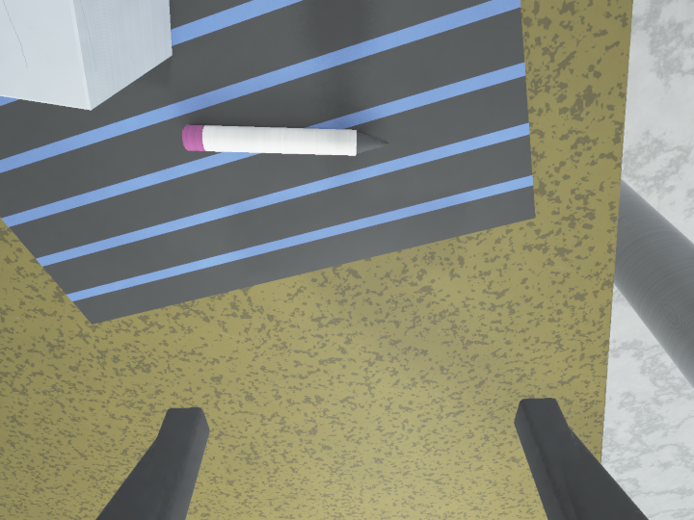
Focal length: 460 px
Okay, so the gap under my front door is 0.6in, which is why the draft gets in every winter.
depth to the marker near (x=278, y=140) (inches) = 9.4
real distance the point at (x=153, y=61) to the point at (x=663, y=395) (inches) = 87.7
